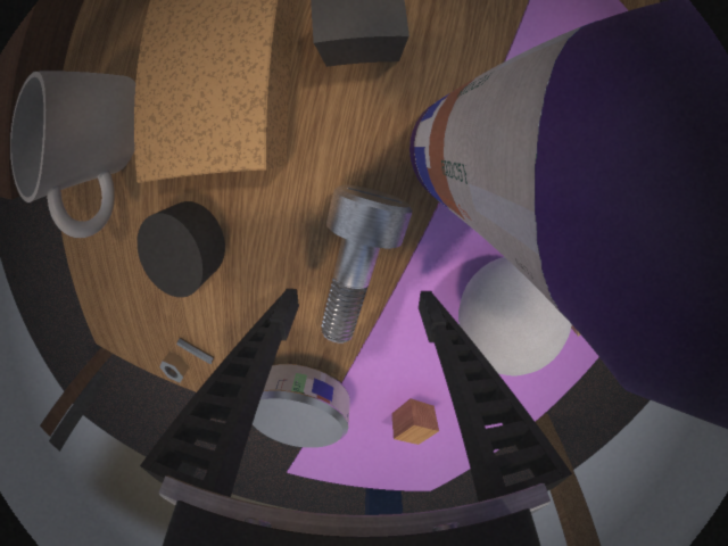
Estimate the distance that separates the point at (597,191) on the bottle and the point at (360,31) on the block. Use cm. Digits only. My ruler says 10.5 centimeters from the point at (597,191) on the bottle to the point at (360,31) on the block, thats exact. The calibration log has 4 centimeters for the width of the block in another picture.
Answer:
10.5
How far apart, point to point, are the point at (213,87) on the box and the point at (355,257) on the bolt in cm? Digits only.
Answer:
10.6
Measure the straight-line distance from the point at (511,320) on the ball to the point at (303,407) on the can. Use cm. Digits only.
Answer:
14.4
